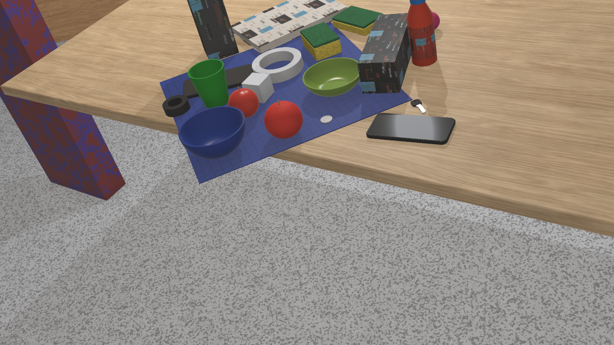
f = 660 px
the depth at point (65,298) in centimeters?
Maybe 219.8 cm.
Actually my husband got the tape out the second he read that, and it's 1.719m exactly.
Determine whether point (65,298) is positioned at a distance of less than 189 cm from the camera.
Yes.
